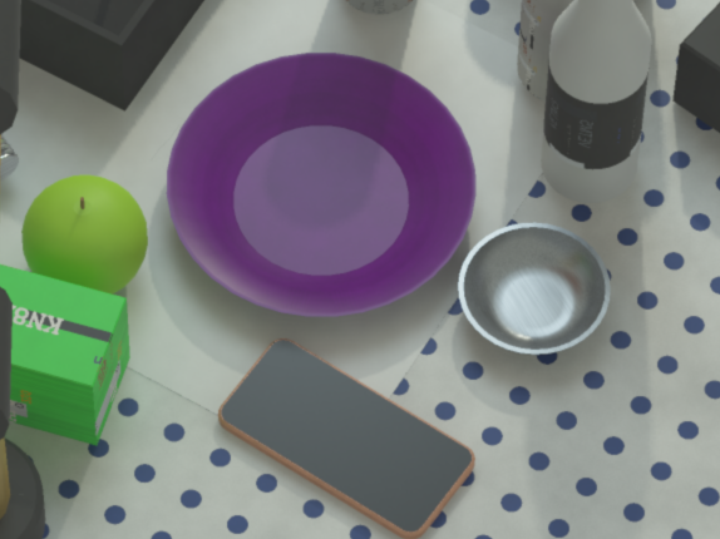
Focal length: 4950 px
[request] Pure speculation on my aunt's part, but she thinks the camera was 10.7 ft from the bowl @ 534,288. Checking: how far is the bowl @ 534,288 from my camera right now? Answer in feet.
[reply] 9.9 ft
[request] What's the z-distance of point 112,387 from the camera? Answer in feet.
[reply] 9.7 ft
